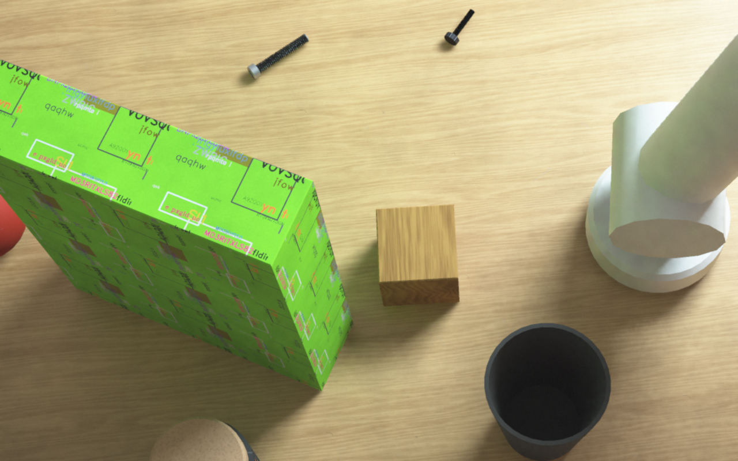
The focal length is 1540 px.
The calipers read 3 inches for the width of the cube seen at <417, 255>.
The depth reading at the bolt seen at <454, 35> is 64.9 inches.
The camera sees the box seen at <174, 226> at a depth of 47 inches.
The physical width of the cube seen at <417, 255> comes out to 3 inches.
